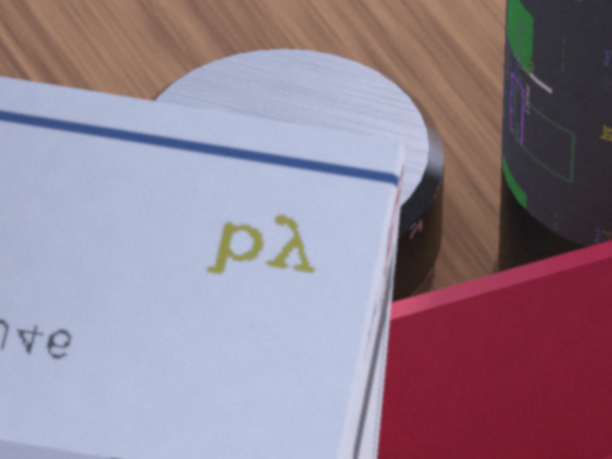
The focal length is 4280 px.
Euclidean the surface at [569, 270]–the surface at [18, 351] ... 18 inches
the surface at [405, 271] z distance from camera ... 44 inches
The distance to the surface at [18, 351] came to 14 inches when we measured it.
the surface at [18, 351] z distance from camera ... 14 inches
